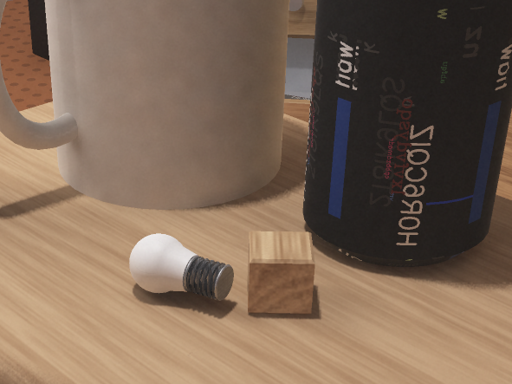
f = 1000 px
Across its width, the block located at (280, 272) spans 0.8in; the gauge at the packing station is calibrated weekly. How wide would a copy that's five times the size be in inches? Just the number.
4
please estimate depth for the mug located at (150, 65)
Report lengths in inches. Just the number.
13.8
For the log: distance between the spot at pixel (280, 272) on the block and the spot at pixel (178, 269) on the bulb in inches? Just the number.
1.3
